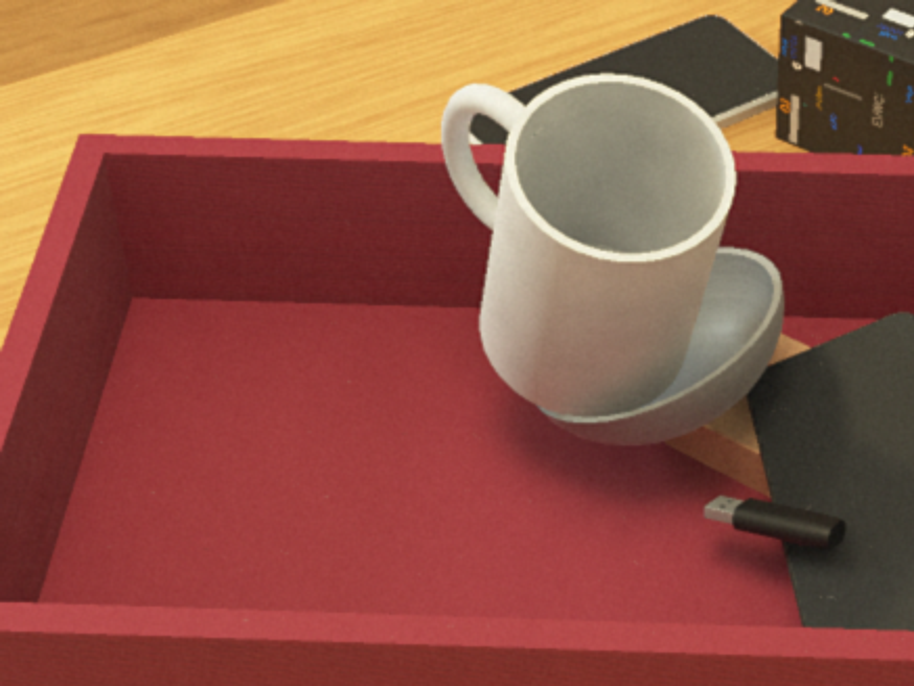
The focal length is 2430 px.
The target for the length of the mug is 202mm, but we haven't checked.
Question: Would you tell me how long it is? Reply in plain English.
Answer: The overall length of the mug works out to 121mm.

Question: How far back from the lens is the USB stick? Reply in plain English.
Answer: The camera sees the USB stick at a depth of 844mm.

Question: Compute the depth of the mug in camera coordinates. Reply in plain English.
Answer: The distance from the camera to the mug is 880mm.

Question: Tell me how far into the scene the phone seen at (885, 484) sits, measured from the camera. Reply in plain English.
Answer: The depth of the phone seen at (885, 484) is 853mm.

